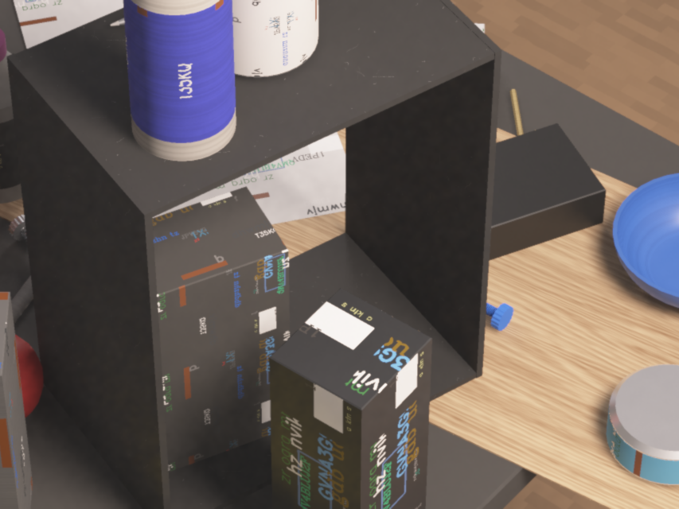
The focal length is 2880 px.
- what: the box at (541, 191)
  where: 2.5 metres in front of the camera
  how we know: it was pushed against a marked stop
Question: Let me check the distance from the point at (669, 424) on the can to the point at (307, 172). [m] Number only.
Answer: 0.44

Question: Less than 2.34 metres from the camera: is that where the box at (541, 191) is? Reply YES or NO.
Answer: NO

